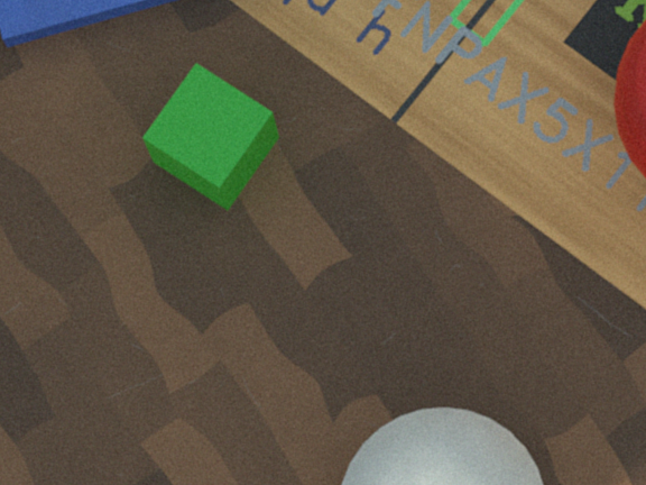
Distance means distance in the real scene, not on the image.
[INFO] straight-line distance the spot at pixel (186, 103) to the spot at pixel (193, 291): 65mm
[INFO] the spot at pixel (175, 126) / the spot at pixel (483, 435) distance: 150mm
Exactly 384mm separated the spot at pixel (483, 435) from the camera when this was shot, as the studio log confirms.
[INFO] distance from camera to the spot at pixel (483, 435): 384mm
